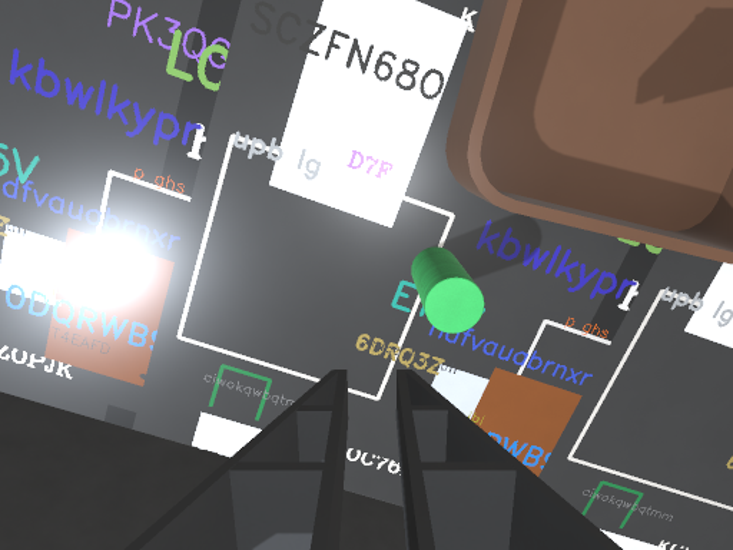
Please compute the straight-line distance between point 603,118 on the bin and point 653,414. 24.7 centimeters
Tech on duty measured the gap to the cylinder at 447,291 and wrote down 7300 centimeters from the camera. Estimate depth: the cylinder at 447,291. 7300 centimeters can't be right. It looks like about 28.2 centimeters.
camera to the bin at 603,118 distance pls 32.9 centimeters
